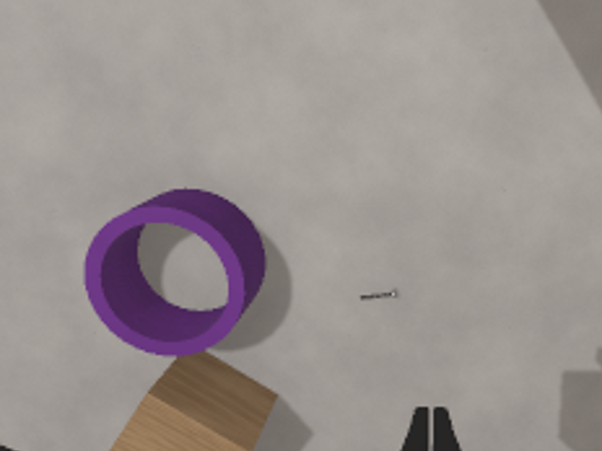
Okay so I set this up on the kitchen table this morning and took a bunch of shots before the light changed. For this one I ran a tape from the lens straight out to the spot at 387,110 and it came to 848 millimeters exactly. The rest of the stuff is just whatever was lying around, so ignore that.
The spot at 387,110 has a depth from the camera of 848 millimeters.
